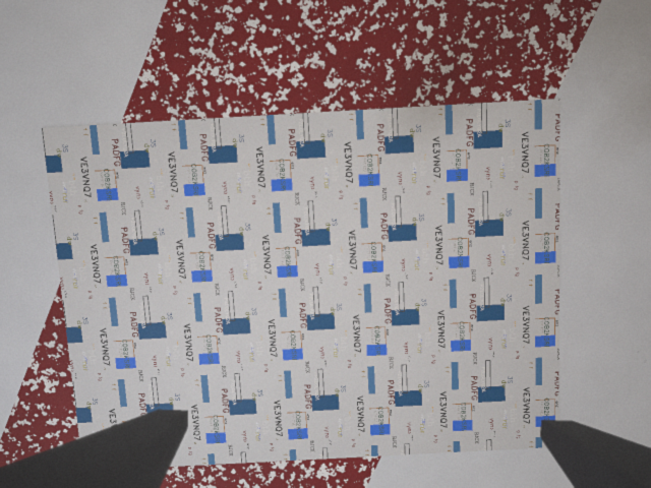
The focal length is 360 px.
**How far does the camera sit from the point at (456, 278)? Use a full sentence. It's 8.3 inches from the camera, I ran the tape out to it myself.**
The point at (456, 278) is at a depth of 8.3 inches.

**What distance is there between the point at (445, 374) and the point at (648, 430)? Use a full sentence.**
Between the point at (445, 374) and the point at (648, 430), the distance is 5.2 inches.

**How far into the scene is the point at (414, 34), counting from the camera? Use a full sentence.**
In camera coordinates, the point at (414, 34) has a depth of 7.8 inches.

